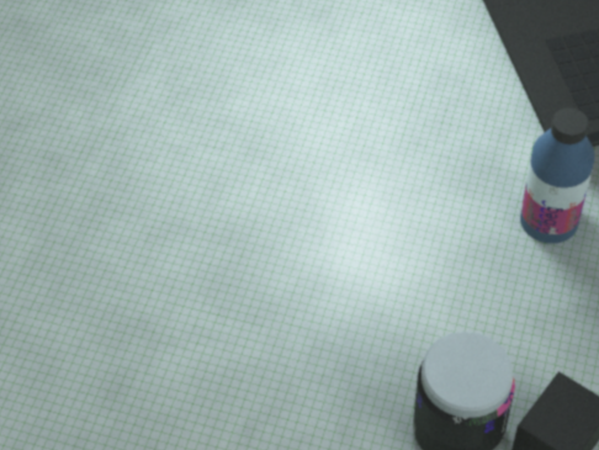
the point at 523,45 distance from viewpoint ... 1.388 metres.
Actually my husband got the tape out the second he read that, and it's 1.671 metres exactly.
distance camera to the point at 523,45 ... 1.671 metres.
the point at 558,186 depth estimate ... 1.431 metres.
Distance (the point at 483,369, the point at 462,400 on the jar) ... 0.039 metres.
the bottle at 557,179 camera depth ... 1.422 metres.
